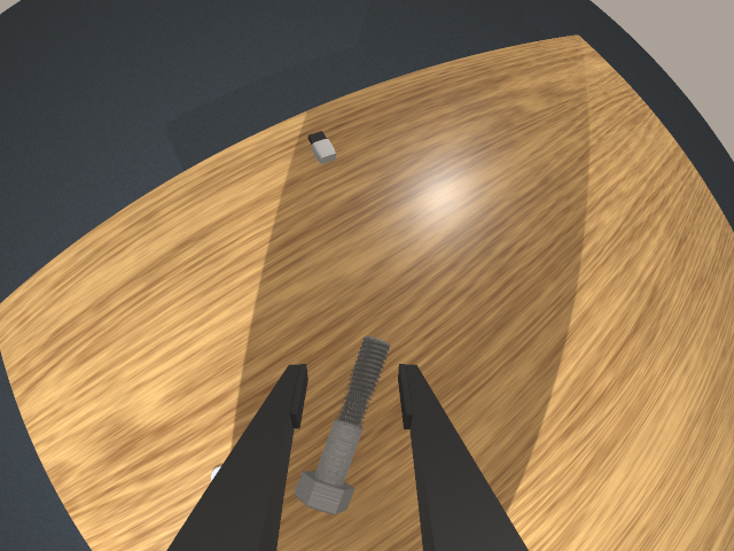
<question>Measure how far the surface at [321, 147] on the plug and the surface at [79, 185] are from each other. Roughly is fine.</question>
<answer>approx. 153 centimeters</answer>
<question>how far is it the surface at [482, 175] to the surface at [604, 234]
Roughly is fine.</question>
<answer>approx. 15 centimeters</answer>
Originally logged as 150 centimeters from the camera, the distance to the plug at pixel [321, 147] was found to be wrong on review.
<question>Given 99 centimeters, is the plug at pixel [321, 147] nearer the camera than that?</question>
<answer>yes</answer>
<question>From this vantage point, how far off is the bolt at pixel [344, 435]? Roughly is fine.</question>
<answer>approx. 21 centimeters</answer>
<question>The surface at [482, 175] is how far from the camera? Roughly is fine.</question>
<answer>approx. 32 centimeters</answer>
